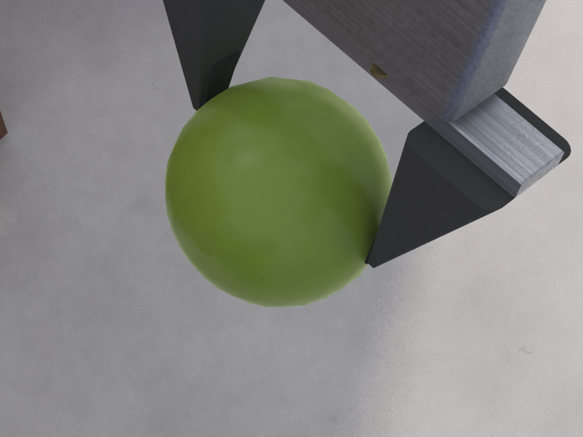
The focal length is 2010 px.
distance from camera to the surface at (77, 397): 28.8 inches
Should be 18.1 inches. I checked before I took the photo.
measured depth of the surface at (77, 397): 18.1 inches
